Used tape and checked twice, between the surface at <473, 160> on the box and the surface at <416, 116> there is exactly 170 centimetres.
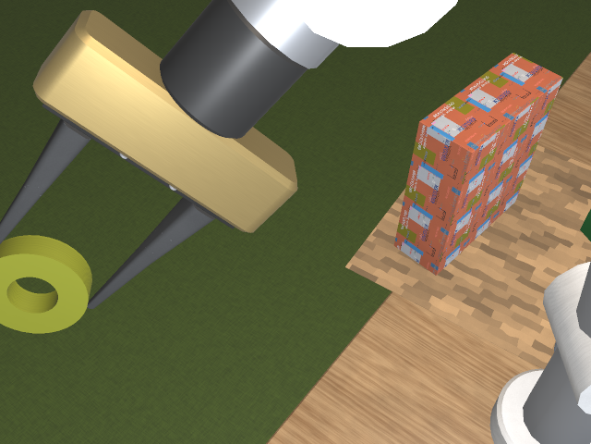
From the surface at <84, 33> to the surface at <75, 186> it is 188.8 centimetres.
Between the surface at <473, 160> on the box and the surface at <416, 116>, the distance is 170 centimetres.
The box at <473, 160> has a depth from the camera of 83 centimetres.
